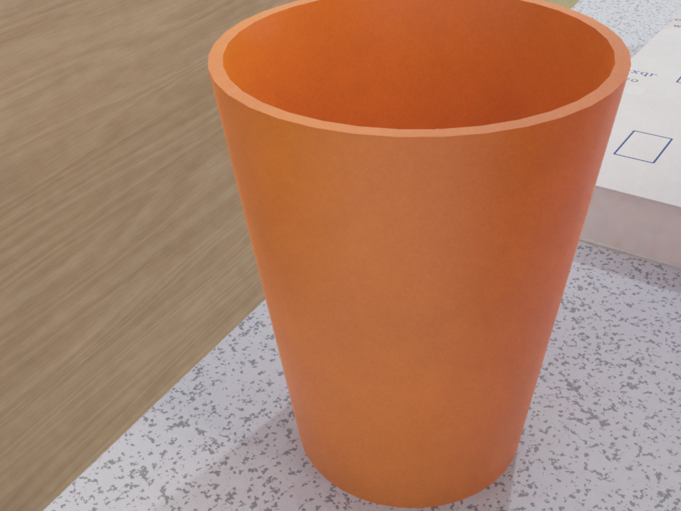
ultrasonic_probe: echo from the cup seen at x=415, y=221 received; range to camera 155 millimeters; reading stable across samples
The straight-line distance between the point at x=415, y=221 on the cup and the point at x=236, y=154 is 41 millimeters.
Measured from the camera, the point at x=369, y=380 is 185 millimeters away.
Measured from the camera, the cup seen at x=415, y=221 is 155 millimeters away.
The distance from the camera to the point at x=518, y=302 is 175 millimeters.
